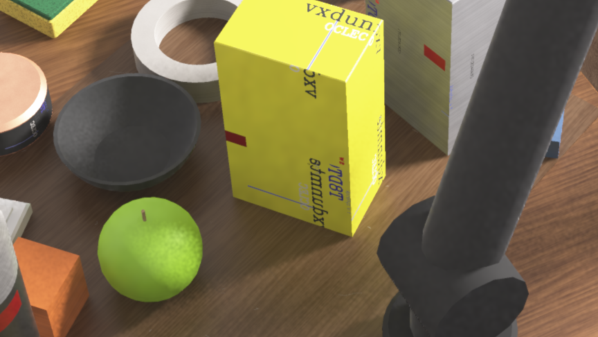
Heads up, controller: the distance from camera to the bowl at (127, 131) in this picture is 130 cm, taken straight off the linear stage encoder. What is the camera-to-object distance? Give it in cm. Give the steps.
Depth ≈ 130.0 cm (as stated)
Answer: 130.0 cm
